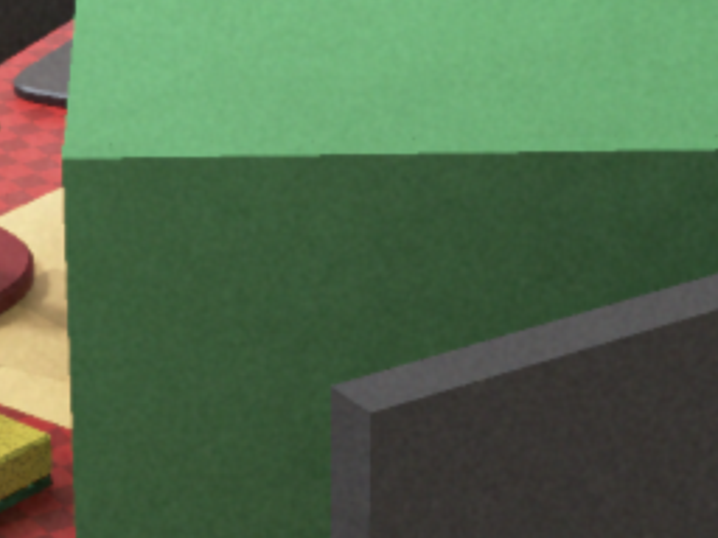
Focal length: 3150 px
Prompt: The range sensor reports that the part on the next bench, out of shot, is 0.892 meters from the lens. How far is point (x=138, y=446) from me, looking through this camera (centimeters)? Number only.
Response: 123.2

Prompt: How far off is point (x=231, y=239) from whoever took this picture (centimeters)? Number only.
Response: 119.8

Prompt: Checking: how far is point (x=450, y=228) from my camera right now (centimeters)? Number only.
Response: 120

